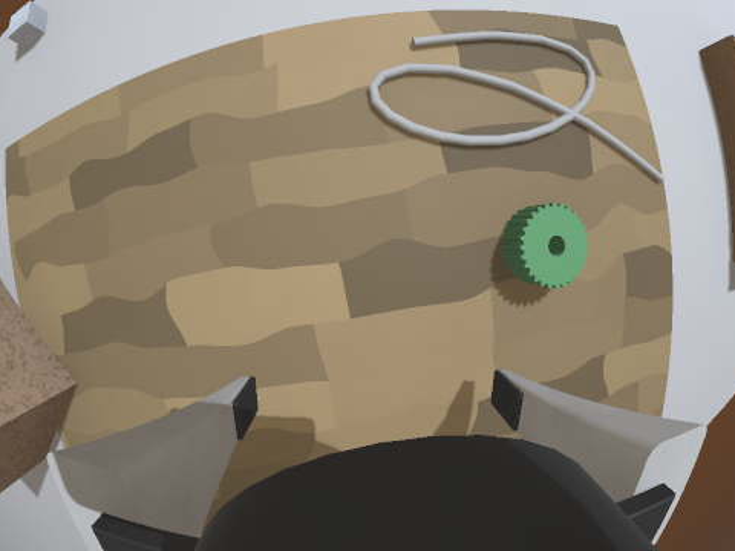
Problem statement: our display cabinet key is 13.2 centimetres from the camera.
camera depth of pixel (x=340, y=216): 15.6 centimetres
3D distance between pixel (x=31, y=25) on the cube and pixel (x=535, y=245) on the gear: 33.3 centimetres
